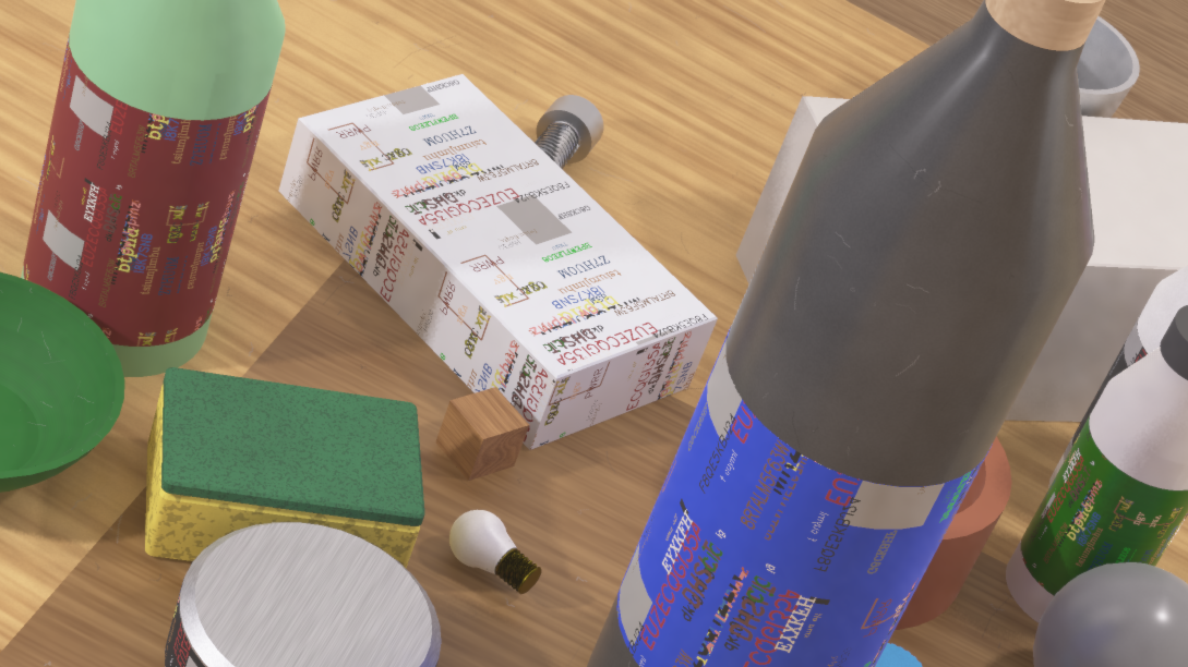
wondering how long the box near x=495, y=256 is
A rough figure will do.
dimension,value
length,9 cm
You said it's 9 cm.

